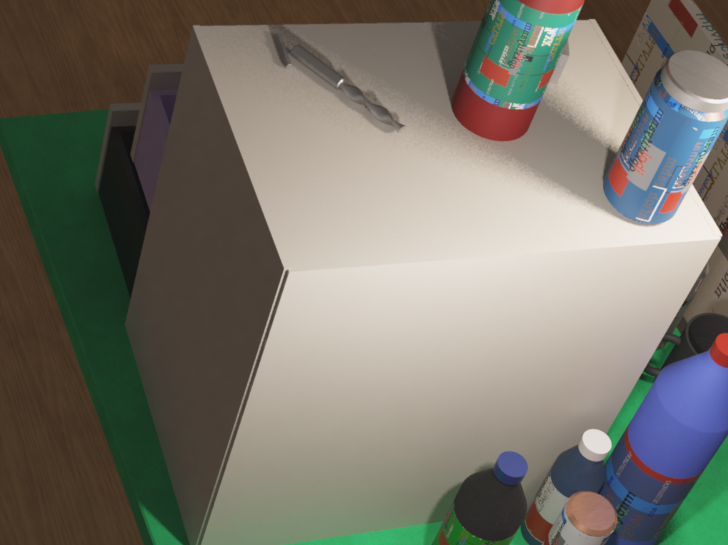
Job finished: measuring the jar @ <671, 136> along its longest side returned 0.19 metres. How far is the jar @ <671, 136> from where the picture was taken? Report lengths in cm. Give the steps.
Actual size = 19.0 cm (your figure)
Edges: (630, 219), (712, 56)
Apparent size = √((712 - 630)² + (219 - 56)²) = 182 px
Focal length ≈ 1680 px
Distance = focal length · actual size / apparent size = 1680 · 19.0 / 182 = 175.4 cm
